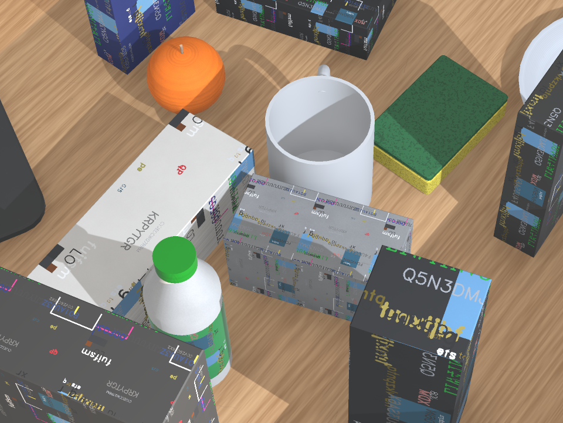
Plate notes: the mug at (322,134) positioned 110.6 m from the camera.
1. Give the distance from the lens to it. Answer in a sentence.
About 110.6 centimetres, going by the photo. Is 110.6 m a typo?
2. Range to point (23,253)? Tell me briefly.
Looks like 108.6 centimetres.
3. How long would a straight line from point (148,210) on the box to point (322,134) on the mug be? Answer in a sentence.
That's roughly 17.8 centimetres.
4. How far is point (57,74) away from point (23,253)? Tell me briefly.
Around 18.7 centimetres.
